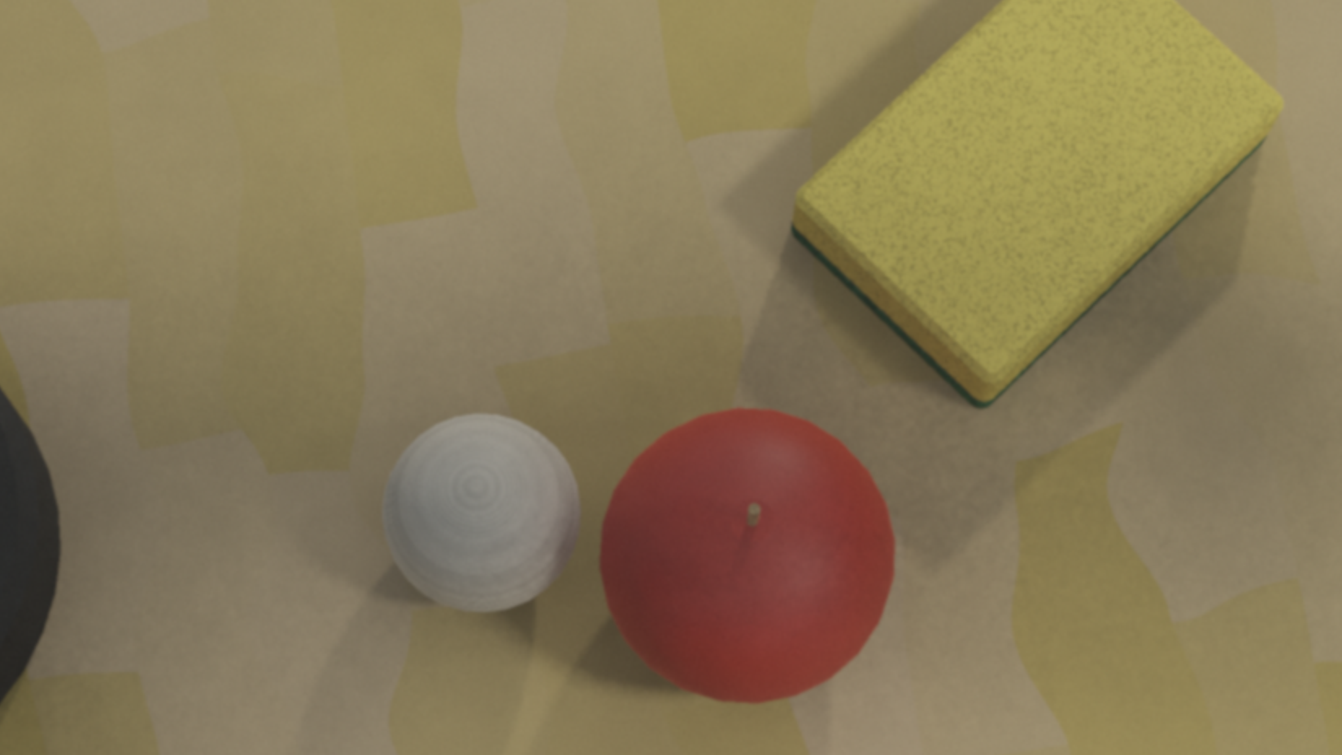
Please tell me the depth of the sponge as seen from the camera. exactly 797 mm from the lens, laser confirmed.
797 mm
